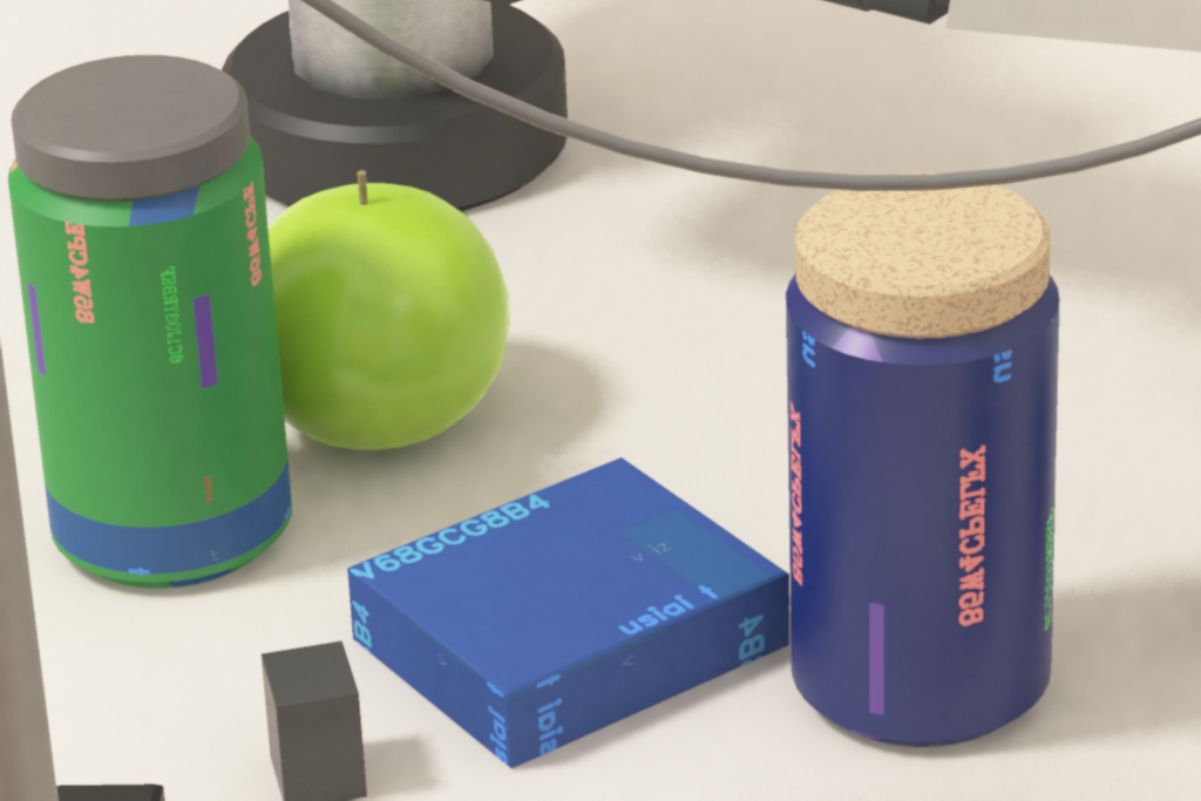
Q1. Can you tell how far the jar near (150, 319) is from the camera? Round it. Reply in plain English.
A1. Close to 108 centimeters.

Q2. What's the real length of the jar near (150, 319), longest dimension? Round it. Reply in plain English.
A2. close to 15 centimeters

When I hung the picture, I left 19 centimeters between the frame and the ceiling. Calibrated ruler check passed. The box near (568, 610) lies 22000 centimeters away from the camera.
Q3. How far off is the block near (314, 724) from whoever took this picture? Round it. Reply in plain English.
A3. The depth is 102 centimeters.

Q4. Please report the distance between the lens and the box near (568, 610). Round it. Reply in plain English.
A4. About 107 centimeters, going by the photo. Is 22000 centimeters a typo?

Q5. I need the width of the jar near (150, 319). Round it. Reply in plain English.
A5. Somewhere near 7 centimeters.

